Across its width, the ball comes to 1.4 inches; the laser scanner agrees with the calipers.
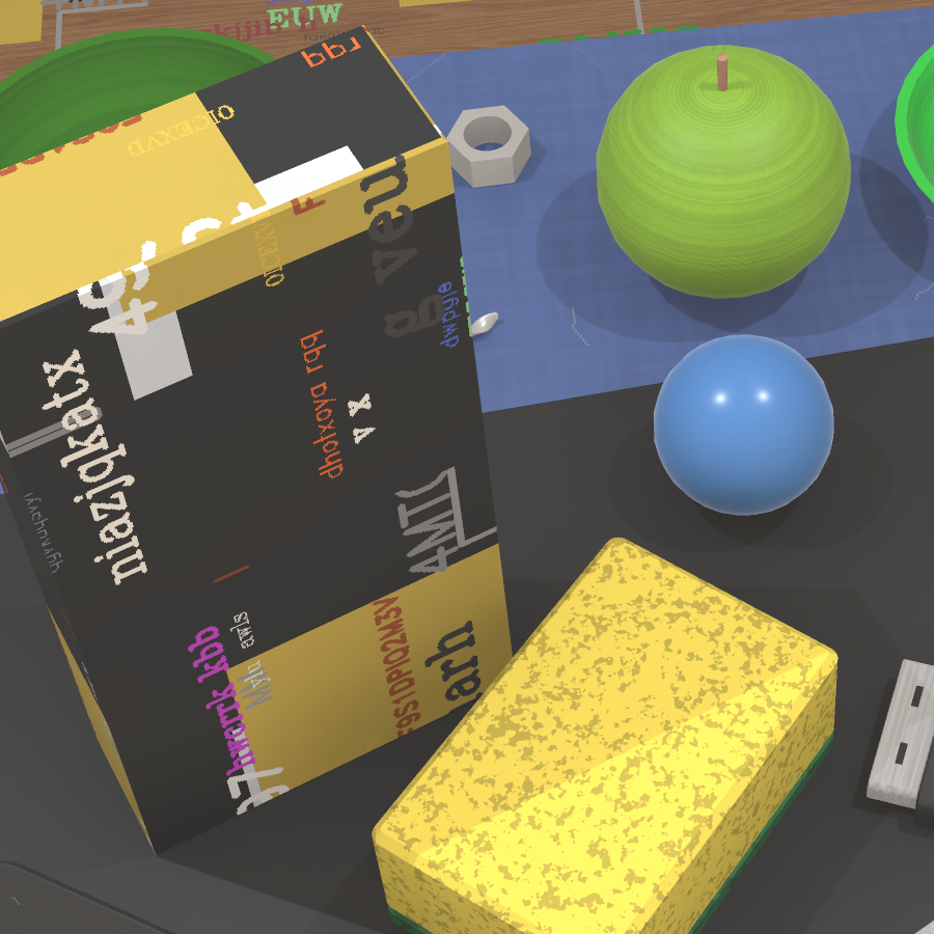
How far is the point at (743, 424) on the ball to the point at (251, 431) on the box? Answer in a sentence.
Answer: I get 4.9 inches.
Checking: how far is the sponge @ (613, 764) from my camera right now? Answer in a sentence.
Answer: It's 18.4 inches away.
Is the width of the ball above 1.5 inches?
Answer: No.
